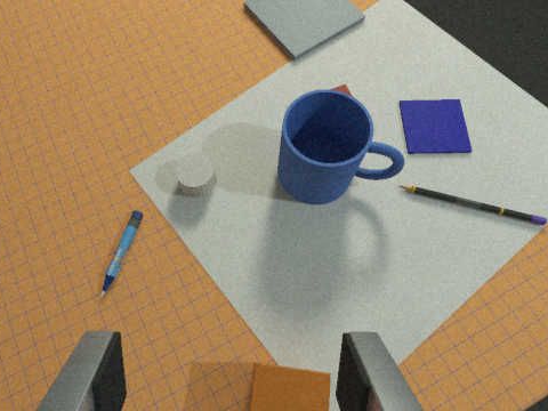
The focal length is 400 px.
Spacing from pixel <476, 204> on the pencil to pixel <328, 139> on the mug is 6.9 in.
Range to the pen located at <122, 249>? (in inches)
16.4 in
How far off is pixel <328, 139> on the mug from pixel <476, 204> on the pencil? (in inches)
6.9 in
